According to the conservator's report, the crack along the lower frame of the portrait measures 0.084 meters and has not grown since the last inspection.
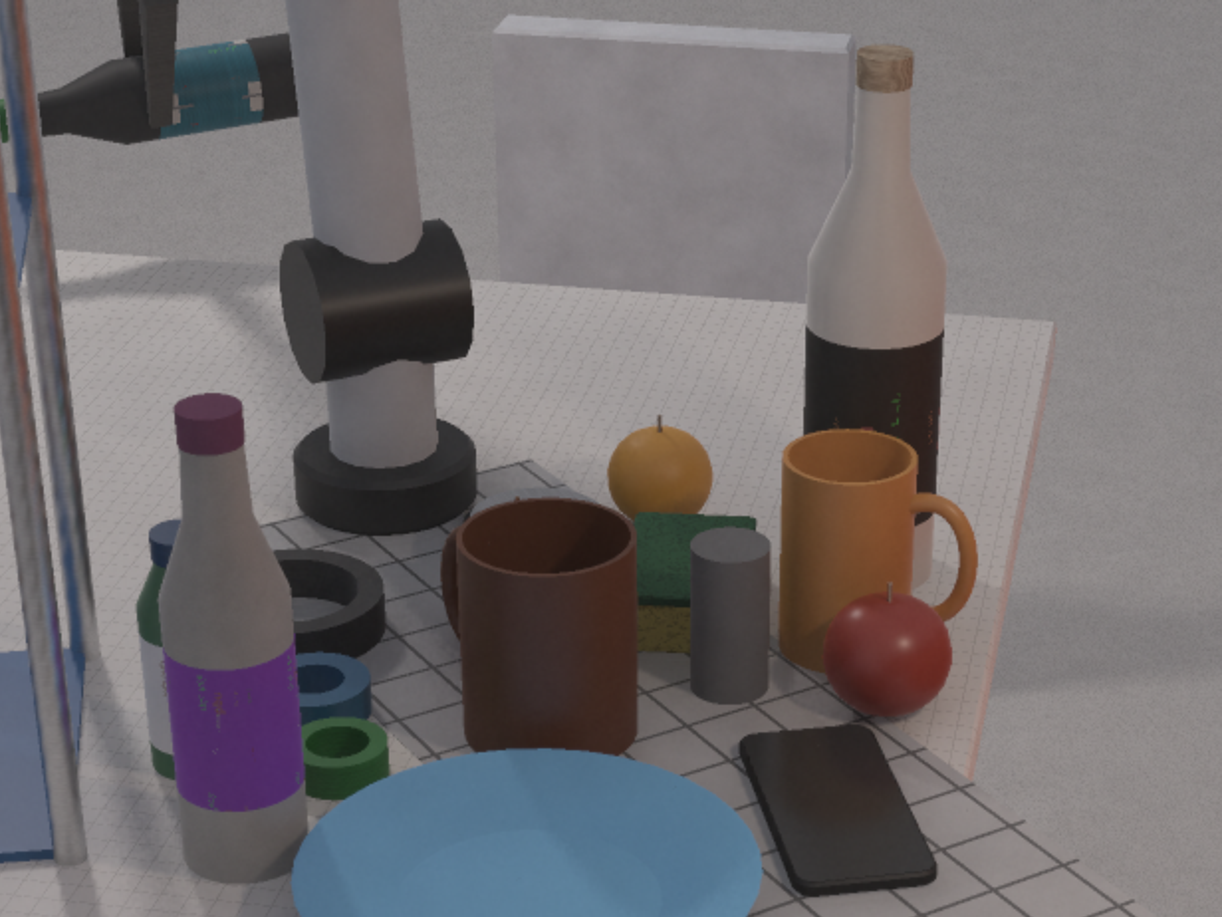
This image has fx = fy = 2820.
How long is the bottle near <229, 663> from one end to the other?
~0.24 meters
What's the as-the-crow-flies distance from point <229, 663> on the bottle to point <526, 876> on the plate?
~0.17 meters
